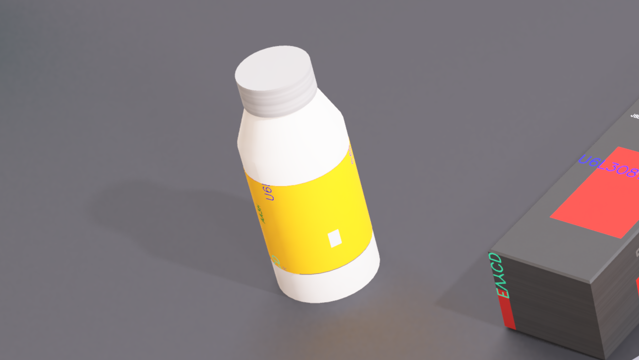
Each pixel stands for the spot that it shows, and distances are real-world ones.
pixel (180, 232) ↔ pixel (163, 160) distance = 5.7 centimetres
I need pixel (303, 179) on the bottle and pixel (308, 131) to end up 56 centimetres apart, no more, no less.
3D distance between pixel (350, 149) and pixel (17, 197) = 19.8 centimetres
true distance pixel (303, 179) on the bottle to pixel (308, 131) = 1.9 centimetres
